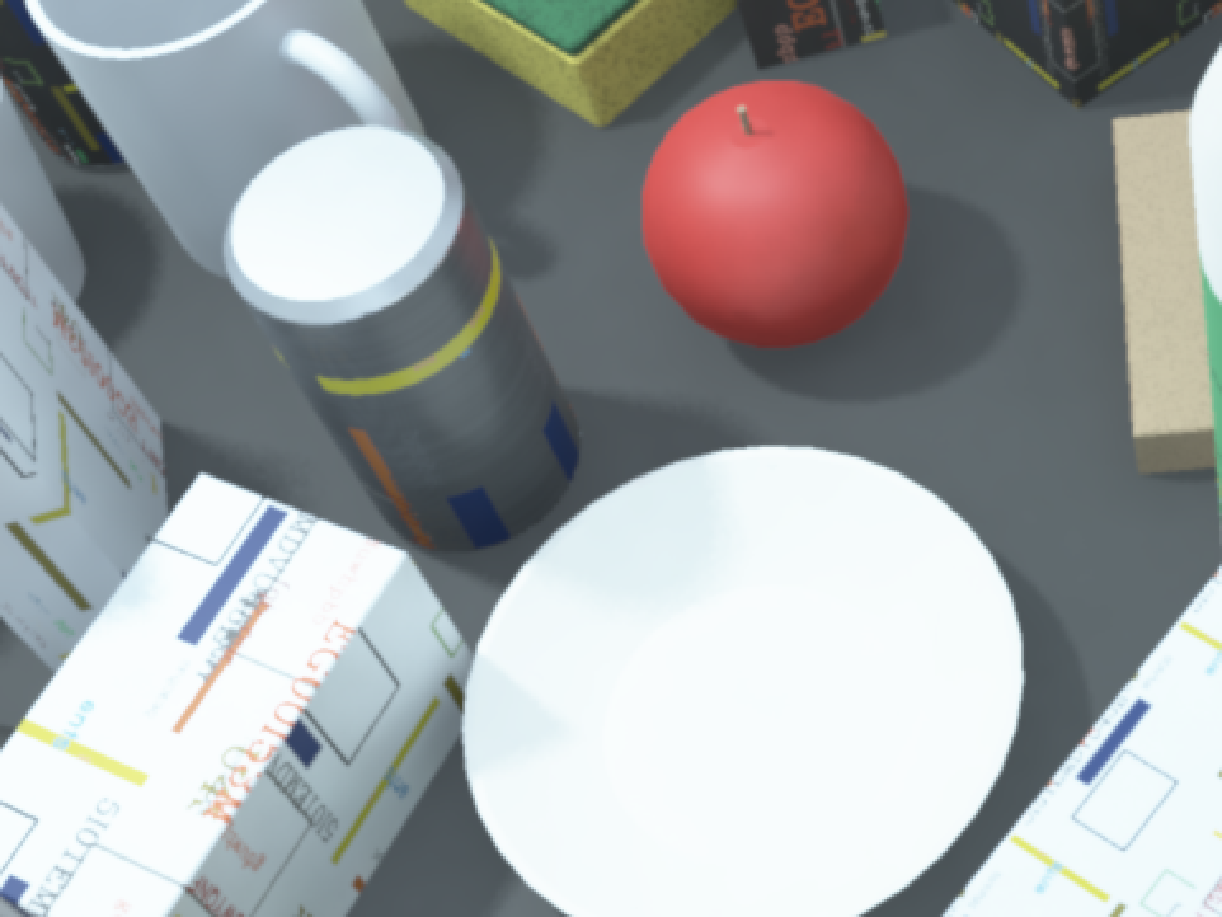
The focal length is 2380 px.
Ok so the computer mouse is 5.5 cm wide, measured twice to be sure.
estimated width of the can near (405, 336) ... 6.3 cm
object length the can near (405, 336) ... 13.1 cm
